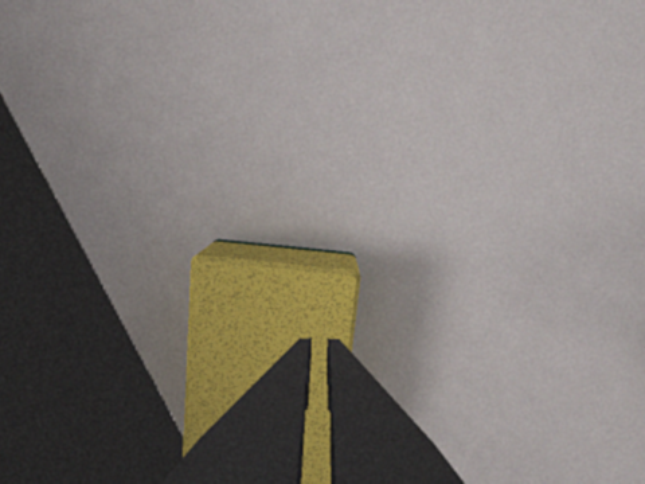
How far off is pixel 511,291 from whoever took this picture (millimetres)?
Roughly 226 millimeters

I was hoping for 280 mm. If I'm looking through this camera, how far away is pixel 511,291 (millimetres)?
Roughly 226 millimeters

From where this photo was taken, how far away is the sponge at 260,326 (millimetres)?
Roughly 191 millimeters

